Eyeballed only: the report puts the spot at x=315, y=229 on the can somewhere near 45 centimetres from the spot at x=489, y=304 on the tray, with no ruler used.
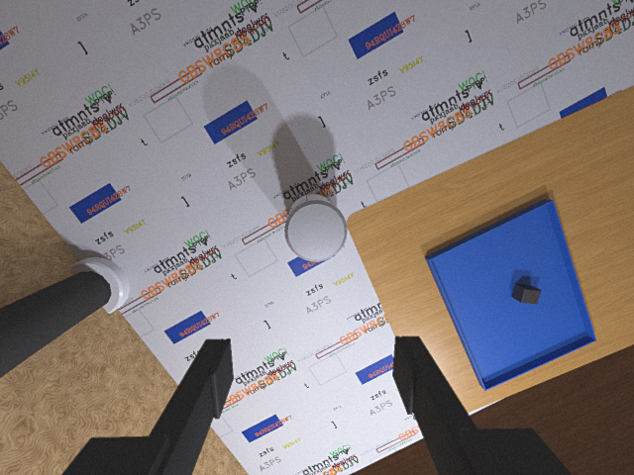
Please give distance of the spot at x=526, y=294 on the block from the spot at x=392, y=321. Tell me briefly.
Just about 21.2 centimetres.
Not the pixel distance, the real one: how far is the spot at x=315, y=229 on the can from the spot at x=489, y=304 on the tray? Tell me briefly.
About 34.9 centimetres apart.
